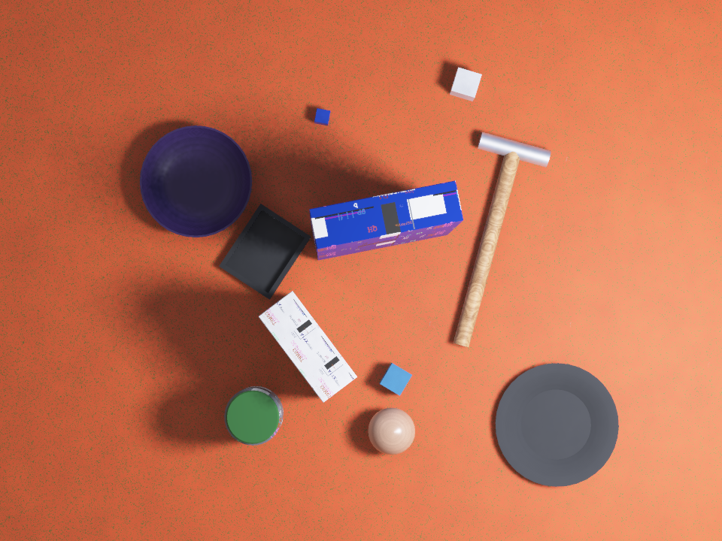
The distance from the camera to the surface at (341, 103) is 250 centimeters.
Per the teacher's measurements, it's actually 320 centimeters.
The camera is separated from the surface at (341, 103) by 320 centimeters.
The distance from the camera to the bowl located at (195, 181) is 318 centimeters.
